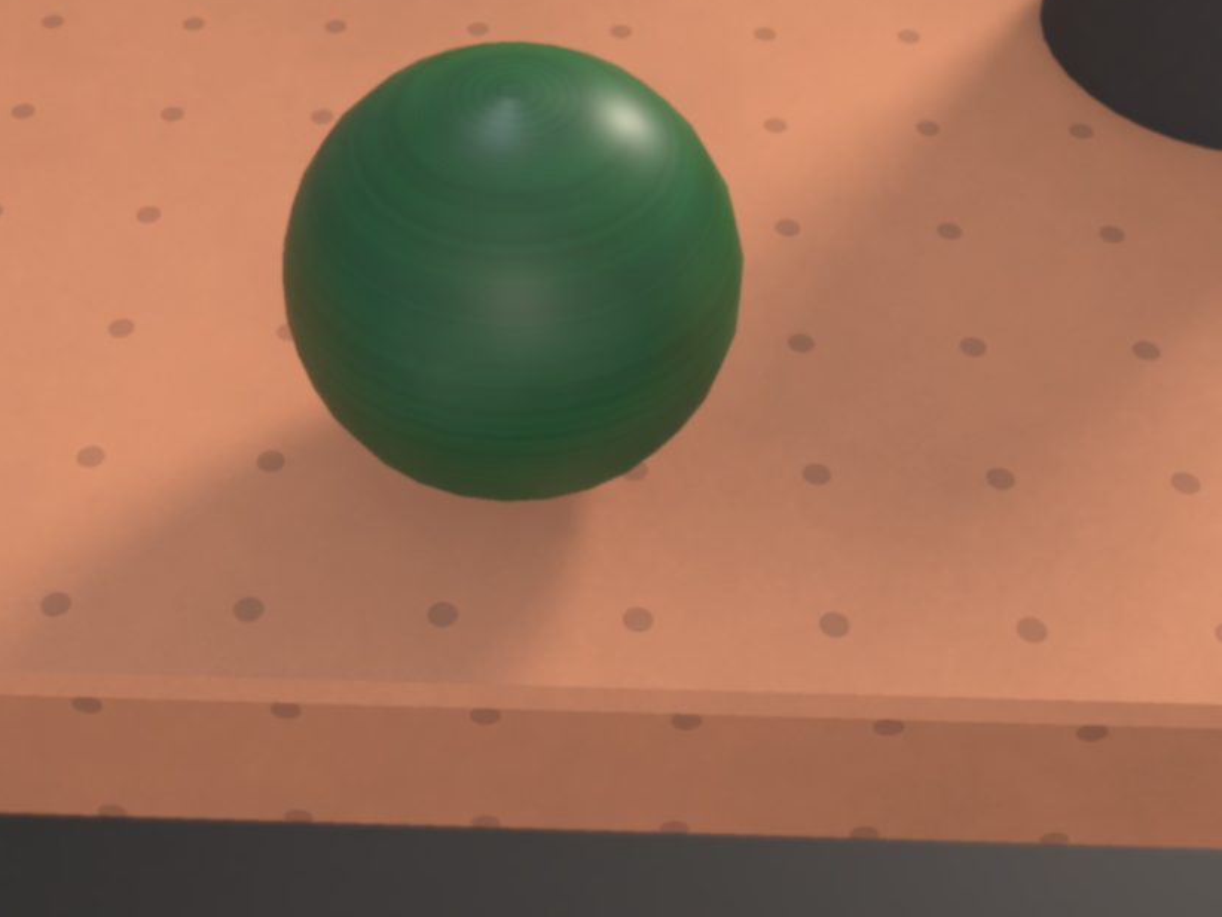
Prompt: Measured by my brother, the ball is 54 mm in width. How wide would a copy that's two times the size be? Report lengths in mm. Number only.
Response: 108

